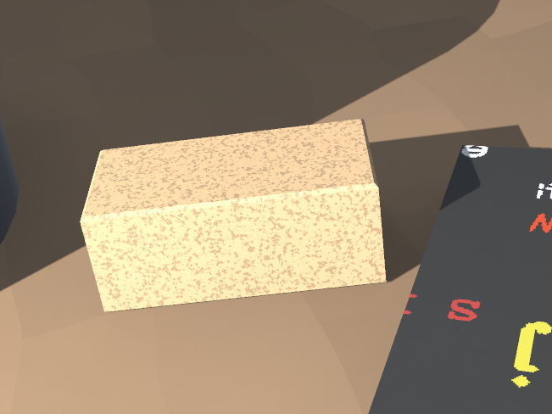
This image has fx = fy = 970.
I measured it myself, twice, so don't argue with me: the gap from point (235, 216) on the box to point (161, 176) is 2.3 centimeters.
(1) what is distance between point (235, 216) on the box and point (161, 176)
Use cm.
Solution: It comes to 2.3 centimeters.
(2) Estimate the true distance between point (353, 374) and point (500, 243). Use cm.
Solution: It comes to 4.5 centimeters.
